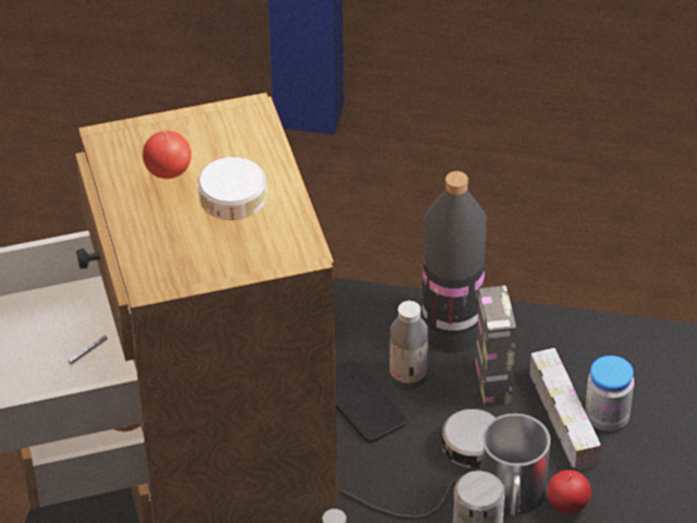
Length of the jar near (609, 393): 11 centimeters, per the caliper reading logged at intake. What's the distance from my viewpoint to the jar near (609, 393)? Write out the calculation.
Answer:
Real size ~ 11.0 cm (given)
Edge pixels: (606, 429), (613, 356)
Apparent size = sqrt((613 - 606)**2 + (429 - 356)**2) = 73 px
Focal length ~ 2350 px
Distance = focal length * real size / apparent size = 2350 * 11.0 / 73 = 354.1 cm
